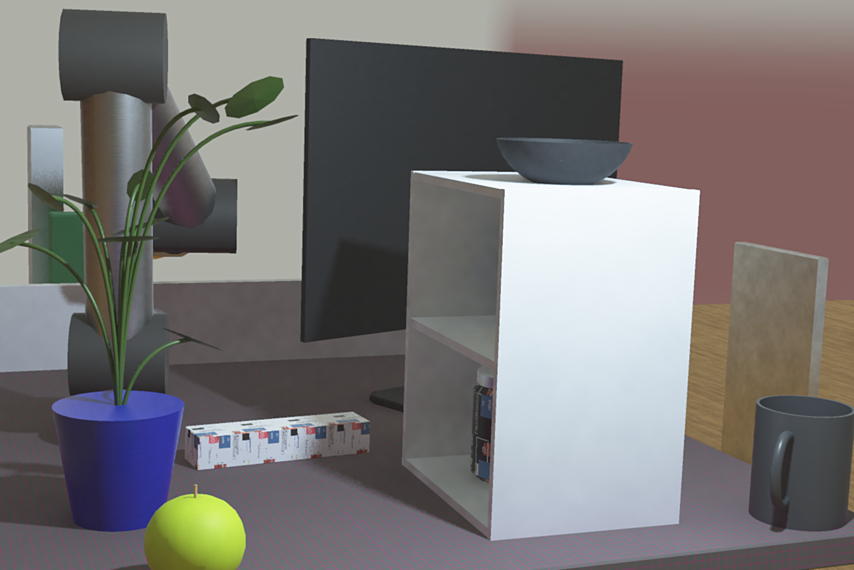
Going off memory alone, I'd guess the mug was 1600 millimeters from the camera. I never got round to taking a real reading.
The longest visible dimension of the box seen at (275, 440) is 198 millimeters.
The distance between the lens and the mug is 1186 millimeters.
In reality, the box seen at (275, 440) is 47 millimeters wide.
